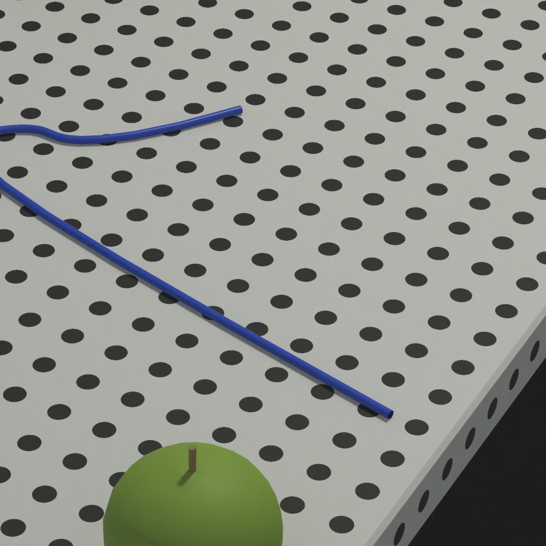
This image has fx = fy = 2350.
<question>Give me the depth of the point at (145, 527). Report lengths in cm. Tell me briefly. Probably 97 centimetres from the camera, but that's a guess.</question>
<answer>Looks like 77.3 centimetres.</answer>
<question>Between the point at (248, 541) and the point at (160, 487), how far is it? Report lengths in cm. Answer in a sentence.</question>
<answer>It's about 3.4 centimetres.</answer>
